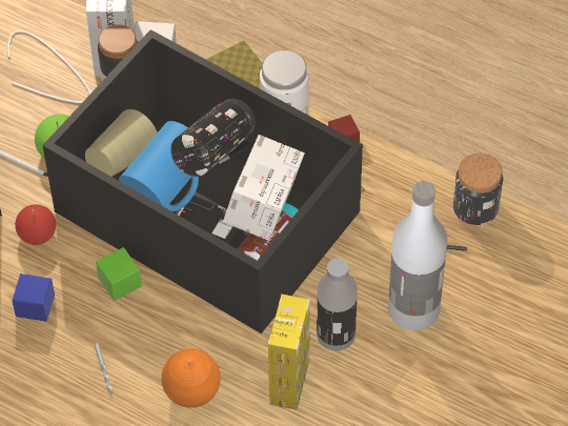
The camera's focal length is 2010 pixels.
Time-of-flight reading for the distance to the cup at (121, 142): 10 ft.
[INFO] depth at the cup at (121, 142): 10 ft.
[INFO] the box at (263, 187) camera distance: 10 ft.
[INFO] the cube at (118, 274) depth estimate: 10 ft.
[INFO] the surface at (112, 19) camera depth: 10 ft.
